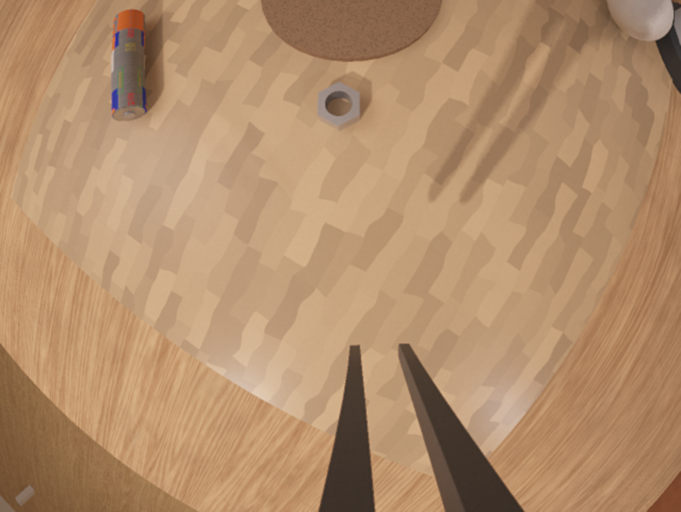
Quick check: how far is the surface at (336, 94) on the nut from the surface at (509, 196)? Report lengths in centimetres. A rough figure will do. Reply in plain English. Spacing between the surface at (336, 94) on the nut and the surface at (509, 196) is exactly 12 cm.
The surface at (336, 94) on the nut and the surface at (509, 196) are 12 cm apart.
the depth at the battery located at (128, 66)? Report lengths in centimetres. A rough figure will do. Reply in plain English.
In camera coordinates, the battery located at (128, 66) has a depth of 16 cm.
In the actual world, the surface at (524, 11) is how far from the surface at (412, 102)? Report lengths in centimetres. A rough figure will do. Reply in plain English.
Straight-line distance, the surface at (524, 11) to the surface at (412, 102): 12 cm.
